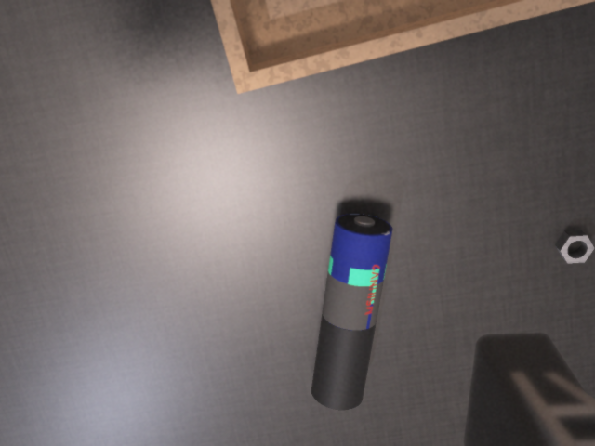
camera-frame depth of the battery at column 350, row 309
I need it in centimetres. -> 20.9 centimeters.
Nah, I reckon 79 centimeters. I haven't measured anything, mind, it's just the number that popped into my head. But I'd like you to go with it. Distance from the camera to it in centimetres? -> 20.9 centimeters.
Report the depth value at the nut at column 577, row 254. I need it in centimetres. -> 22 centimeters.
